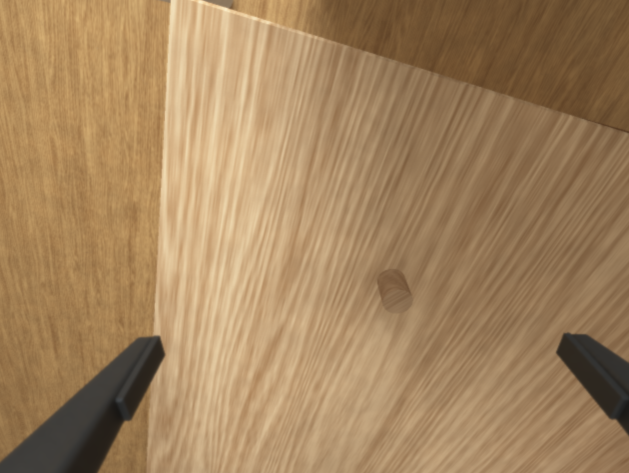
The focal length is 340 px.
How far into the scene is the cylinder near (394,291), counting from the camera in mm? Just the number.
322
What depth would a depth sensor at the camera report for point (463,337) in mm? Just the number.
398
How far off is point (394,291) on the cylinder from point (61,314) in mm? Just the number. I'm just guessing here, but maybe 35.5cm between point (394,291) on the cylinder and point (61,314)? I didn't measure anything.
1336
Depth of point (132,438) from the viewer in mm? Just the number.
1582
